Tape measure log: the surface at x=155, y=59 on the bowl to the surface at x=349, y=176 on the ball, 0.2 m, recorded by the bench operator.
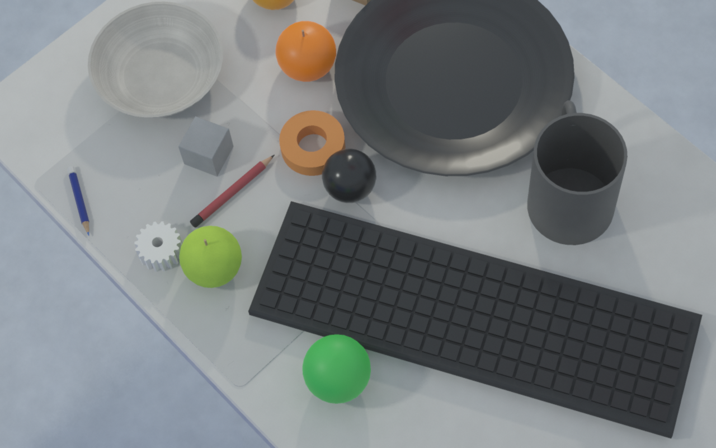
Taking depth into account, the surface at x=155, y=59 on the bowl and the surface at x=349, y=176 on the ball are 0.2 m apart.
